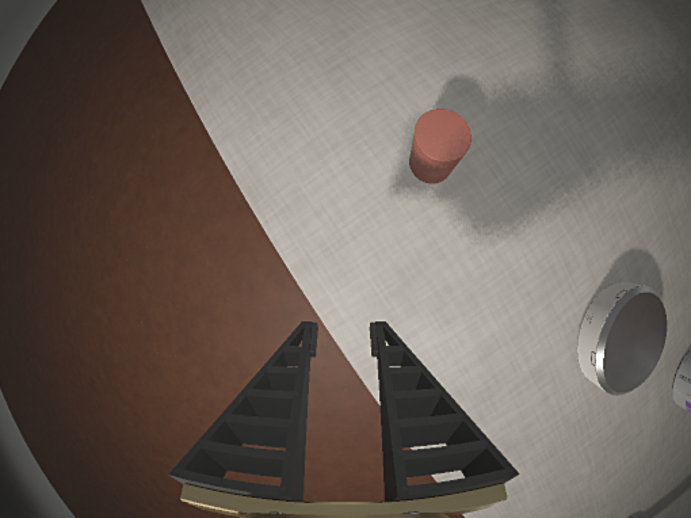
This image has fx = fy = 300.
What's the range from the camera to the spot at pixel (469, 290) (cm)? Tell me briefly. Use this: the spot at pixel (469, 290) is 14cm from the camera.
The spot at pixel (469, 290) sits 14cm from the camera.
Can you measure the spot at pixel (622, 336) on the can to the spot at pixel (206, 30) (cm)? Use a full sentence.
As the crow flies, the spot at pixel (622, 336) on the can to the spot at pixel (206, 30) is 32cm.
